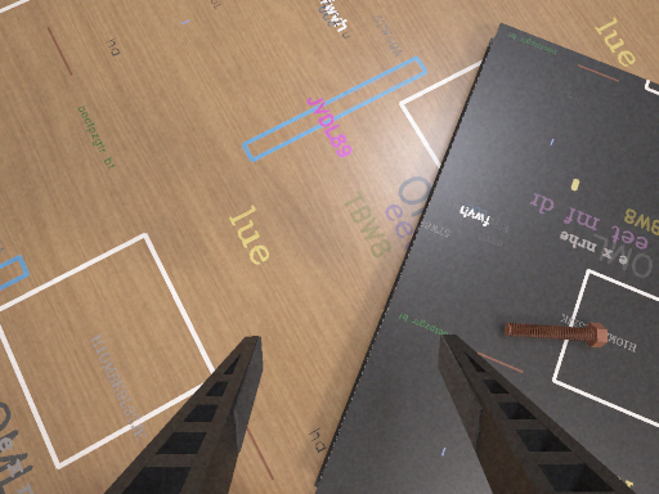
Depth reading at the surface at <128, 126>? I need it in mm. Roughly 211 millimeters from the viewpoint.
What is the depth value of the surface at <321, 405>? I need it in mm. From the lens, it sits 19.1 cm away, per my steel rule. That's 191 millimeters.
